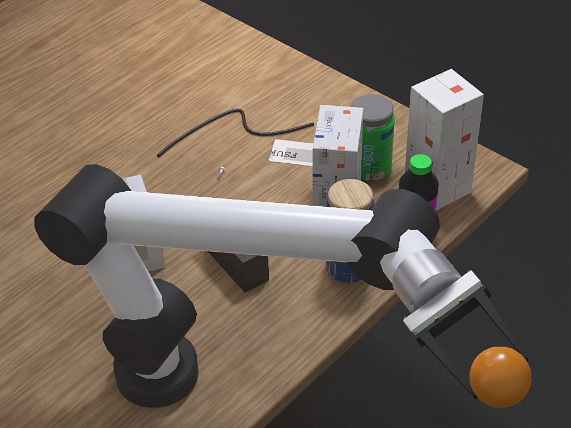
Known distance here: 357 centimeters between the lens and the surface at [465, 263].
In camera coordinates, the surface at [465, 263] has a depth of 357 centimeters.
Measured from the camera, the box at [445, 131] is 228 centimeters away.
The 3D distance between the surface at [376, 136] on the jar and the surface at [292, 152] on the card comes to 23 centimeters.
